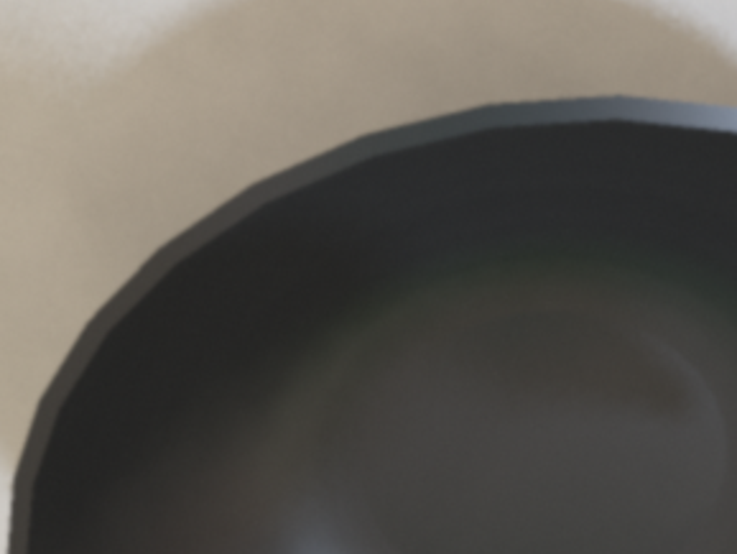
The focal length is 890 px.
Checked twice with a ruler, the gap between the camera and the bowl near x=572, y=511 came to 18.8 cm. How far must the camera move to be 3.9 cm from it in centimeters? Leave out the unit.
14.9
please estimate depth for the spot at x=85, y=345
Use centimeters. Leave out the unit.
12.9
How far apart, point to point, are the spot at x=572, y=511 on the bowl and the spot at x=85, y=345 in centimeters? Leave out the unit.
11
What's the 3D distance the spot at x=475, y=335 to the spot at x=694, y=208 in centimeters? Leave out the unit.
5
